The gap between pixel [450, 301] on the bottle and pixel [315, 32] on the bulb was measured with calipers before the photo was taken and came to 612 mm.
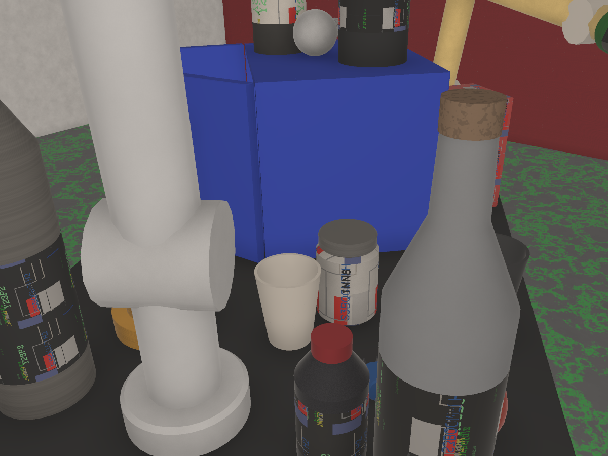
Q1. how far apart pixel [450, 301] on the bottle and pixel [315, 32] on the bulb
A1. 612 mm

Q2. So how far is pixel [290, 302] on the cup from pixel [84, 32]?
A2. 354 mm

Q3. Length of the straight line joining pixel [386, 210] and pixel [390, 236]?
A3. 46 mm

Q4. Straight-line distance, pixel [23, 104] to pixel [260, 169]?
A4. 4101 mm

